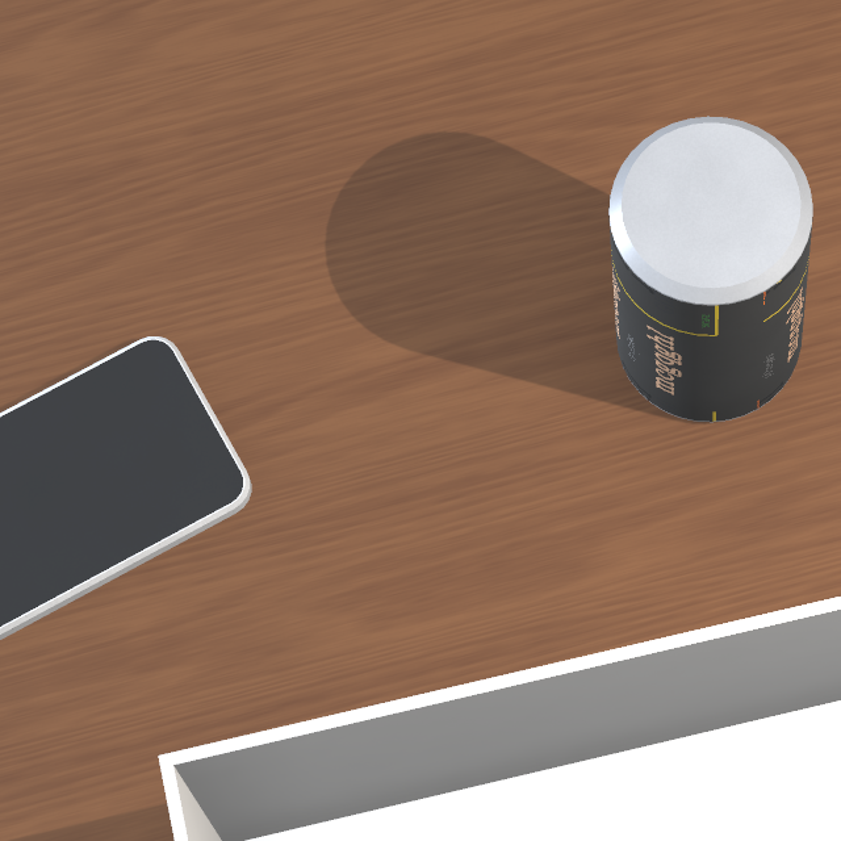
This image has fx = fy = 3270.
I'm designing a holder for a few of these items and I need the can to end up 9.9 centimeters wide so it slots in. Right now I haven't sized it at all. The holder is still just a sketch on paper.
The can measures 6.3 centimeters across.
